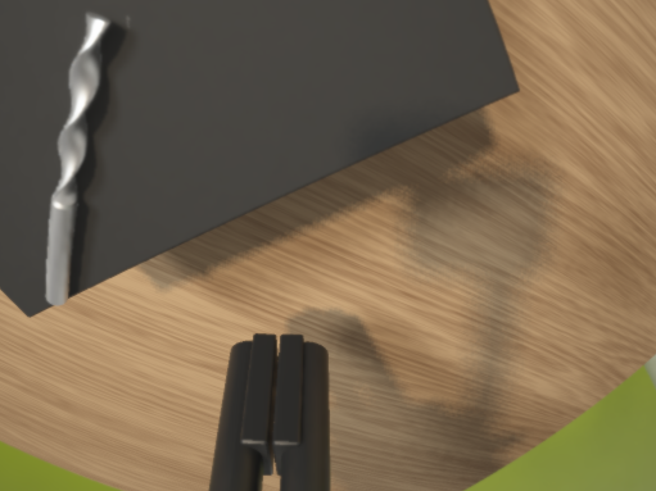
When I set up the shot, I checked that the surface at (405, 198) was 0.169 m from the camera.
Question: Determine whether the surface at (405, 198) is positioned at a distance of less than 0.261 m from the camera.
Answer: Yes

